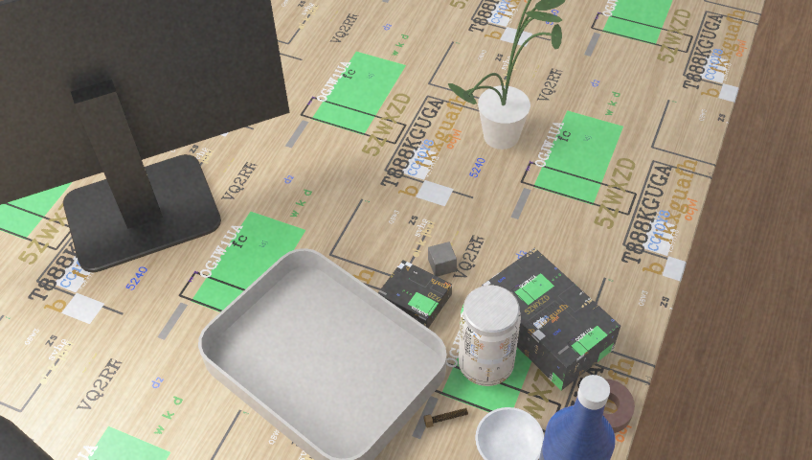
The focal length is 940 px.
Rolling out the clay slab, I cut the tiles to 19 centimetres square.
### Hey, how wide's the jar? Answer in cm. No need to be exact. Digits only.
7

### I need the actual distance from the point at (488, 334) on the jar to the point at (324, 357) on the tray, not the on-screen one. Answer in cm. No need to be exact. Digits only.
26

